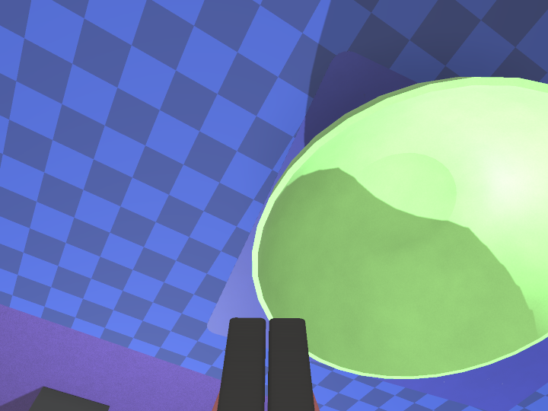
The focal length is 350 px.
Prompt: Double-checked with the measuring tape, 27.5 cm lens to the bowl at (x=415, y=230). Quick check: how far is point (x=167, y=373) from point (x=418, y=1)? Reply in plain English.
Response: A string stretched from point (x=167, y=373) to point (x=418, y=1) would measure 210.1 cm.

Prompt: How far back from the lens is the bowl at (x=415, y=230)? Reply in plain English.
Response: The bowl at (x=415, y=230) sits 27.5 cm from the camera.

